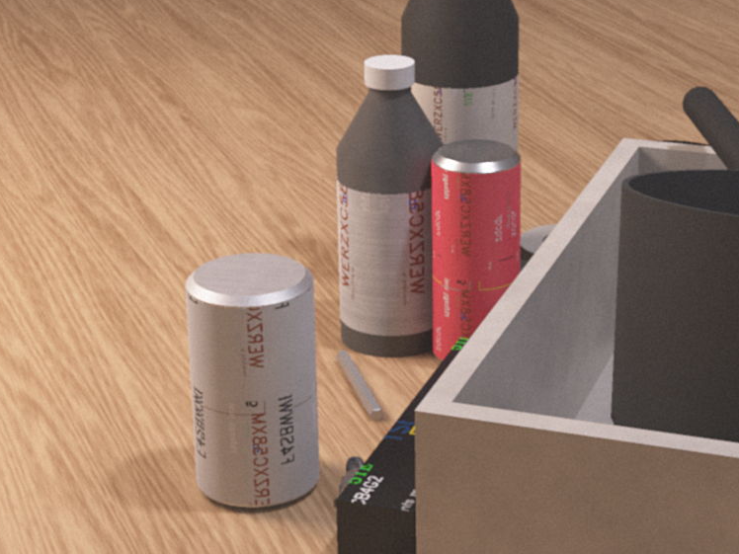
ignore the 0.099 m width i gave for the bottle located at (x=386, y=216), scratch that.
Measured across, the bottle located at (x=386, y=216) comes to 0.058 m.
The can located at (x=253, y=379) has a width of 0.065 m.
